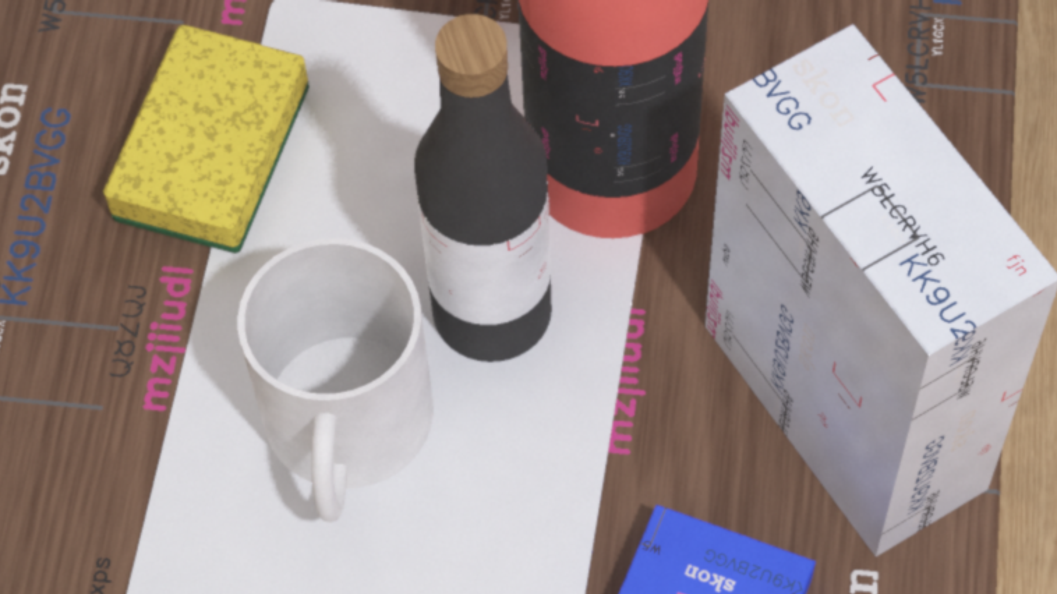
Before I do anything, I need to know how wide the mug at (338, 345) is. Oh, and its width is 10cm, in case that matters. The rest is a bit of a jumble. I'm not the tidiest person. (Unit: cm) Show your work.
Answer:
True span = 10.0 cm (as stated)
No estimate is needed, so the answer is 10.0 cm.
